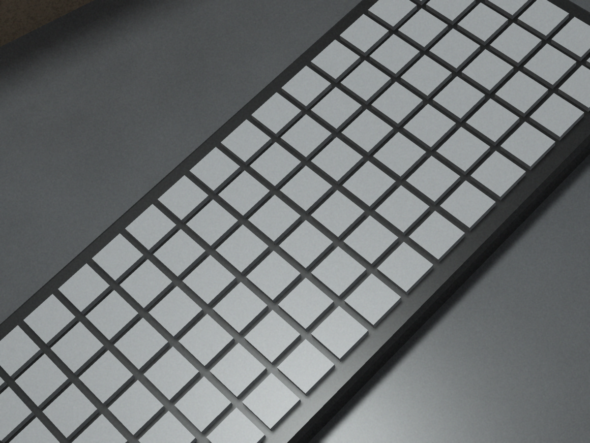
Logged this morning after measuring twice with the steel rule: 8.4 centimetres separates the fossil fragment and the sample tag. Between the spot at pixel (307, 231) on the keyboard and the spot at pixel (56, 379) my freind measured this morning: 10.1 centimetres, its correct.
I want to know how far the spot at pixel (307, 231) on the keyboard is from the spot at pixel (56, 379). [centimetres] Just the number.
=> 10.1
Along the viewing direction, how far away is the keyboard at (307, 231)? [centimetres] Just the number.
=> 38.2
